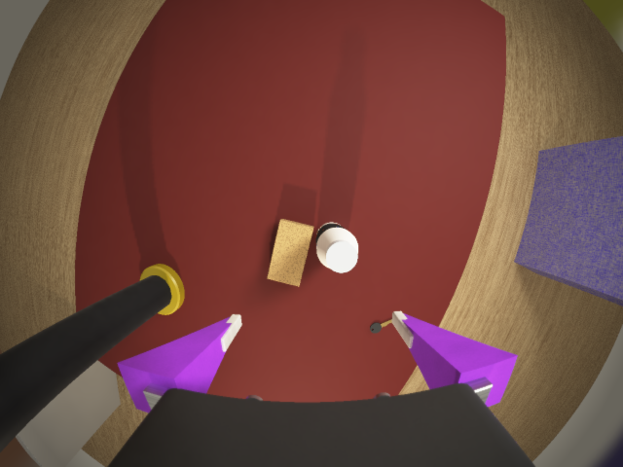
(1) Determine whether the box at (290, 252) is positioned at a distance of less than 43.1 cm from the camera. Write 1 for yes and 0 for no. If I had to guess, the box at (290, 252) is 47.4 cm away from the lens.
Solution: 1
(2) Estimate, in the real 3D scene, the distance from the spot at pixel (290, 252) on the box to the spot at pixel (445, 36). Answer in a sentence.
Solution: The direct distance between the spot at pixel (290, 252) on the box and the spot at pixel (445, 36) works out to 49.8 cm.
